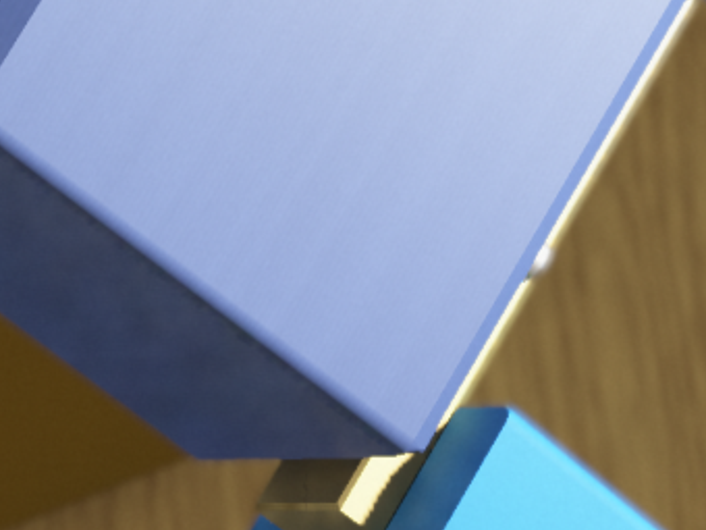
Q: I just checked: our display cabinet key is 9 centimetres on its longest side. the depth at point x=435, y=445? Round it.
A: 62 centimetres
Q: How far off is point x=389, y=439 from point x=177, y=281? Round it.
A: 3 centimetres
